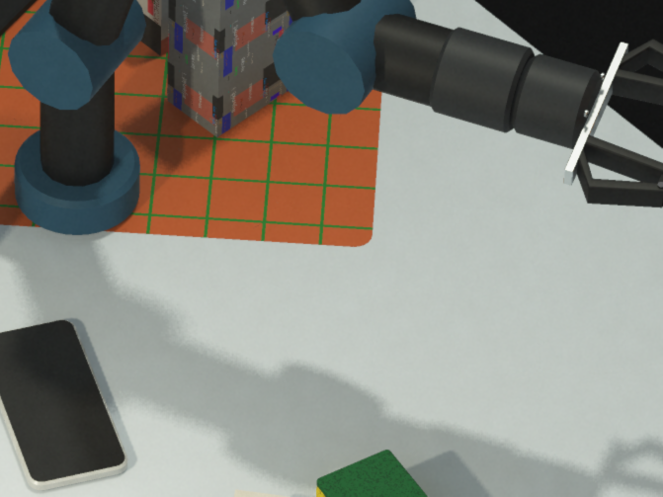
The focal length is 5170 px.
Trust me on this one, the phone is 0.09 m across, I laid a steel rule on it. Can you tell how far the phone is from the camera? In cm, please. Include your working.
Actual size = 9.0 cm, as given
Edge pixels: (4, 422), (99, 387)
Size in pixels = √((99 − 4)² + (422 − 387)²) = 101 px
Distance = focal length × actual size / size in pixels = 5170 × 9.0 / 101 = 460.7 cm
